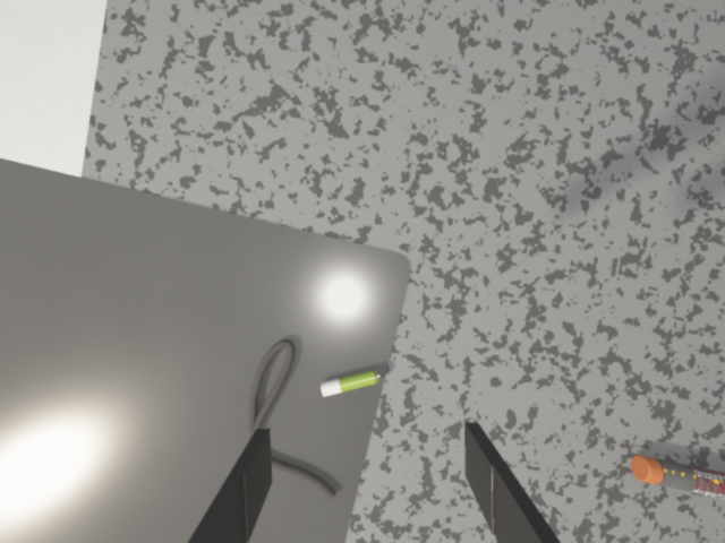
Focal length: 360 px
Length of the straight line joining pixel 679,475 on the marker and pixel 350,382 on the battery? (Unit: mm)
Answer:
I'd say 257 mm.
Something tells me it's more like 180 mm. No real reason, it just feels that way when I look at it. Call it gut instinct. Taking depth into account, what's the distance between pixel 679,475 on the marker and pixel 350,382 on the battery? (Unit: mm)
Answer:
It comes to 257 mm.
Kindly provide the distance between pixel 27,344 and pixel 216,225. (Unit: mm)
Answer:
approx 172 mm
